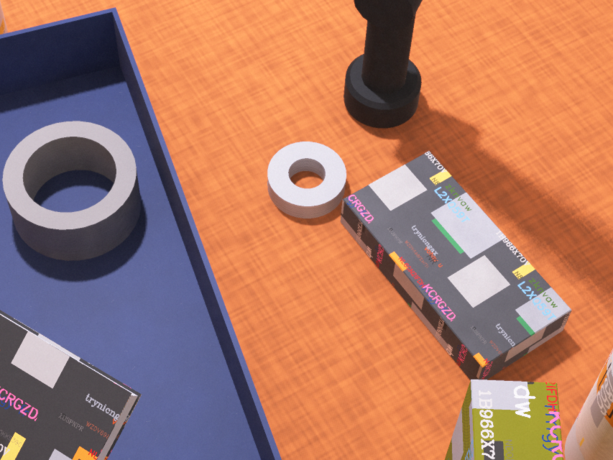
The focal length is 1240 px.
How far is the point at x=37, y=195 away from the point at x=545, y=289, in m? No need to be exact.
0.43 meters.

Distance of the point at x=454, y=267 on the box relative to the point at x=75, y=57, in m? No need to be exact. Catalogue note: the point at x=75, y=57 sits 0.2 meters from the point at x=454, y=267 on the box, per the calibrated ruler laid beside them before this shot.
0.2 meters.

